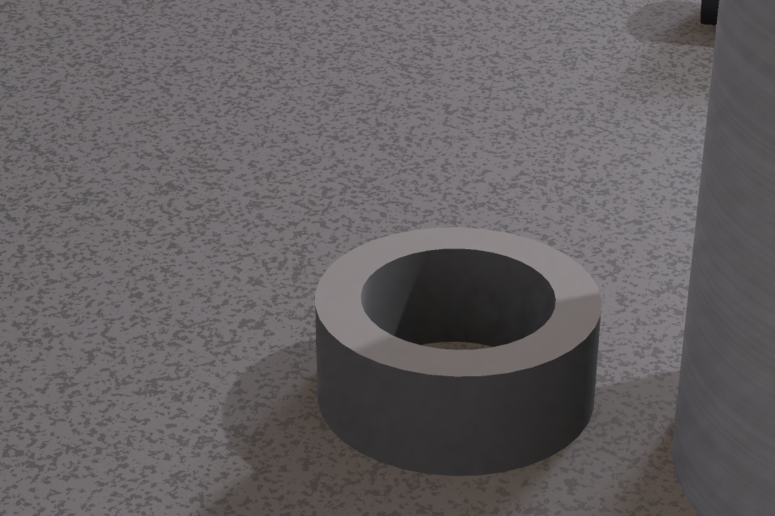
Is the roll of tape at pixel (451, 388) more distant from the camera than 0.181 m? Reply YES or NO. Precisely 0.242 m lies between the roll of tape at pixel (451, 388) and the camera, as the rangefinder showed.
YES
